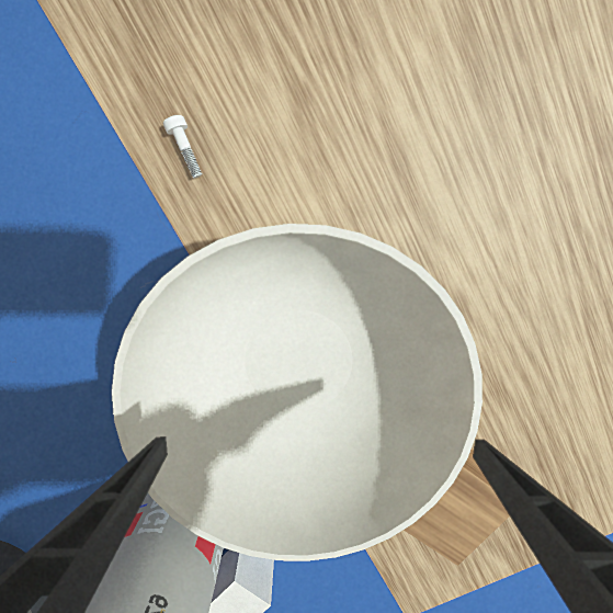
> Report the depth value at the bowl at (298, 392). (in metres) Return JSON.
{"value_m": 0.196}
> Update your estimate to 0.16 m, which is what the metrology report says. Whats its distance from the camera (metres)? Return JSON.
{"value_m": 0.16}
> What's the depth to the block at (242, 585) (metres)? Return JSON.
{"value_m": 0.162}
